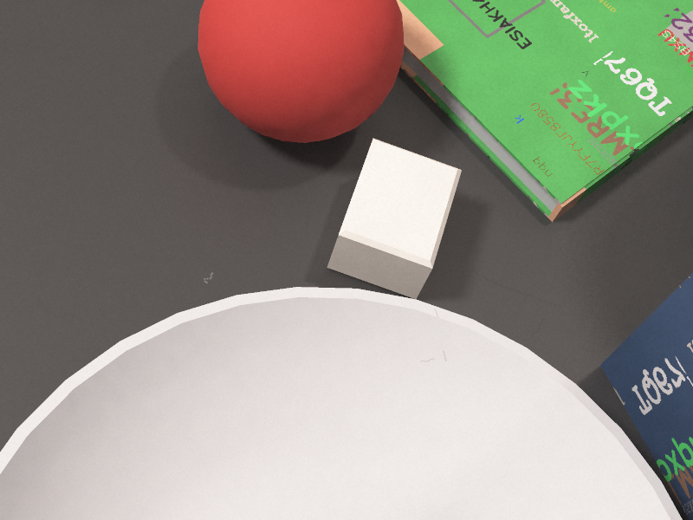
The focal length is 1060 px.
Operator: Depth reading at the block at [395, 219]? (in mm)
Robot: ~306 mm
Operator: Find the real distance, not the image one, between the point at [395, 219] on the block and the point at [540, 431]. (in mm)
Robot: ~72 mm
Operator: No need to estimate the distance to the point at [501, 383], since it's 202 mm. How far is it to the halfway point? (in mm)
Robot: 101 mm
